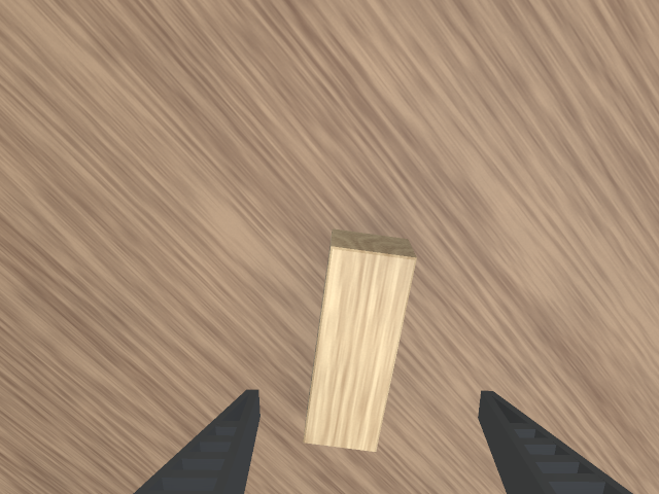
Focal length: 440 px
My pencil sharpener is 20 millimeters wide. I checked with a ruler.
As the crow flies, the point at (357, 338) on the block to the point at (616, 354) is 125 millimeters.
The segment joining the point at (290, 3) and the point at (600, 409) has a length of 228 millimeters.
